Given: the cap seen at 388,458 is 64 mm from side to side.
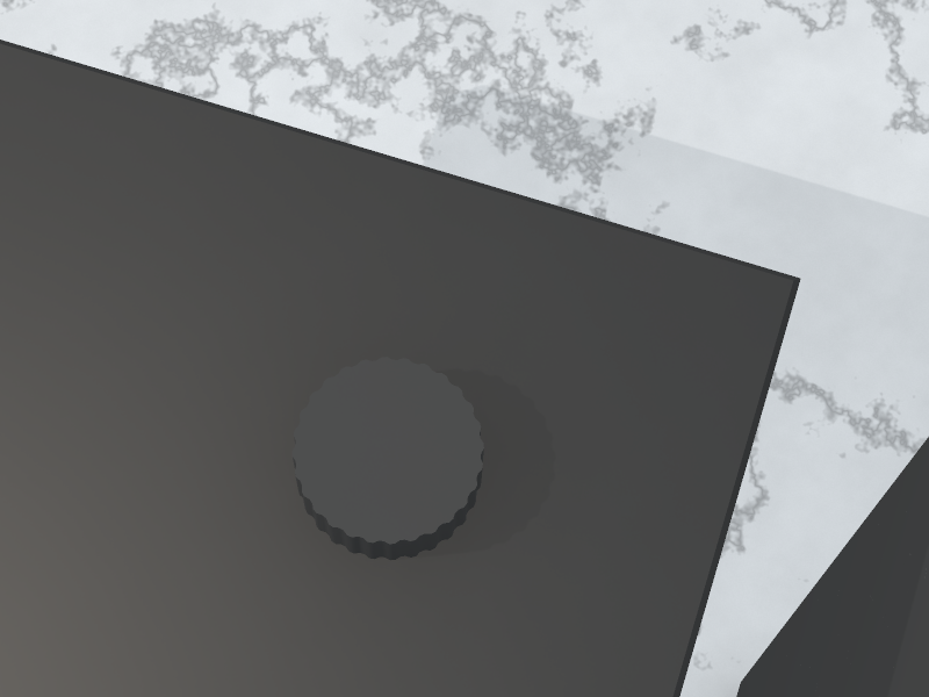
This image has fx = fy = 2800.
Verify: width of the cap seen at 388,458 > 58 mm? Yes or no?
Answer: yes
